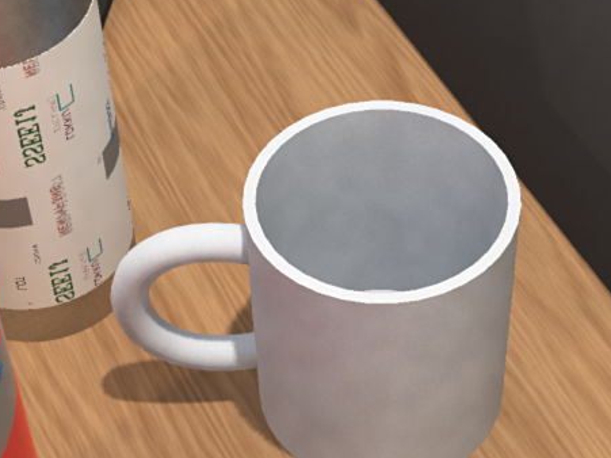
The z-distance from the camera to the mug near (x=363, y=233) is 0.46 m.
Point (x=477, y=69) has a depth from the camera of 0.67 m.
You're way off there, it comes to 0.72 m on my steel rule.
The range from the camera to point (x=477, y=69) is 0.72 m.
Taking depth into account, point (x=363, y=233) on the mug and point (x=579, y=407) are 0.08 m apart.
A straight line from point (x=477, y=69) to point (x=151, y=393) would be 0.28 m long.
